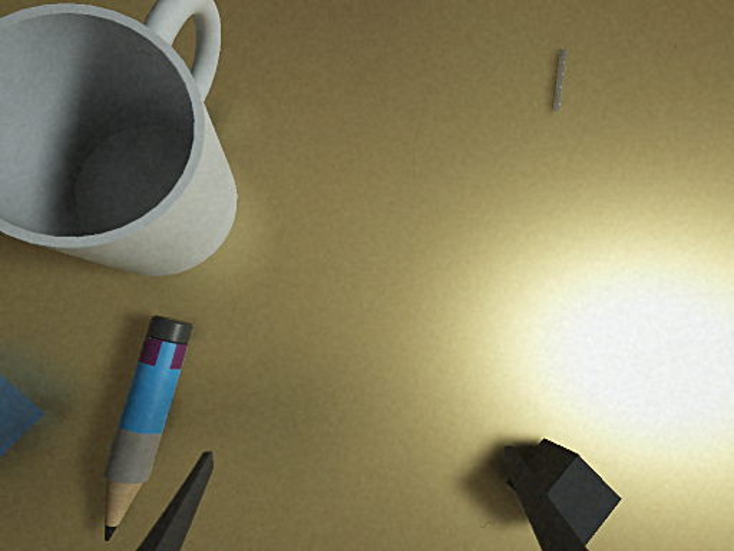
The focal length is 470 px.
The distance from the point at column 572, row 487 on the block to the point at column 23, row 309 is 256 mm.
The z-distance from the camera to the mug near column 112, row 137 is 218 mm.
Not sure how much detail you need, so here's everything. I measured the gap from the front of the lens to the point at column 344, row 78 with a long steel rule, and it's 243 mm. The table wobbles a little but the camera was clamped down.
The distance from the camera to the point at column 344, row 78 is 243 mm.
